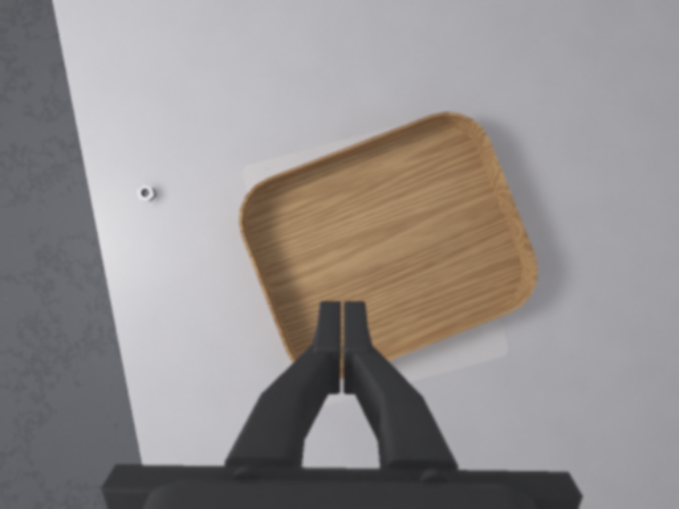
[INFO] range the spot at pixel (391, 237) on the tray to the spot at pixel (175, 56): 31.4 cm
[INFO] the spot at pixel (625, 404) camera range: 43 cm
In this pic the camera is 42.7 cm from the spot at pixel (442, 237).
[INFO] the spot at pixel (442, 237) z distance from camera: 42.7 cm
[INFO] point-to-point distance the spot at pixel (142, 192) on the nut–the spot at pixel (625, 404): 58.3 cm
